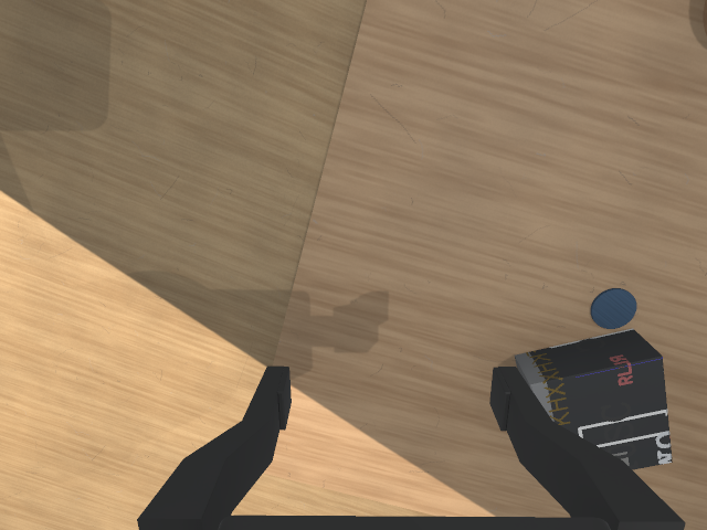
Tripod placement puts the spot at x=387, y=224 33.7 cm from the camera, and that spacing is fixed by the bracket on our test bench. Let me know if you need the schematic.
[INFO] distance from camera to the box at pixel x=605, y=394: 33 cm
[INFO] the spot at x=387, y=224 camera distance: 33.7 cm
